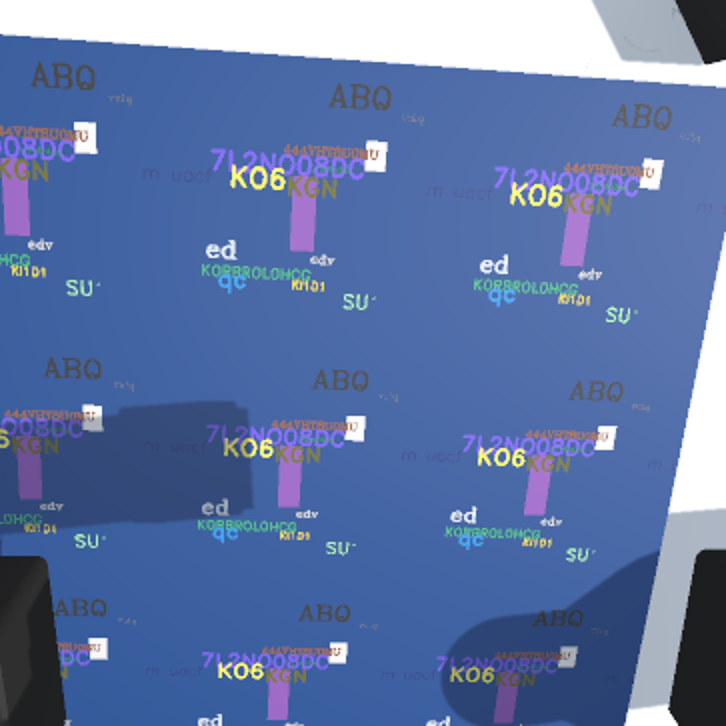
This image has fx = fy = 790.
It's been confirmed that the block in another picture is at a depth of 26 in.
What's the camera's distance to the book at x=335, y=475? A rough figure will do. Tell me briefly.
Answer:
Approximately 7 in.
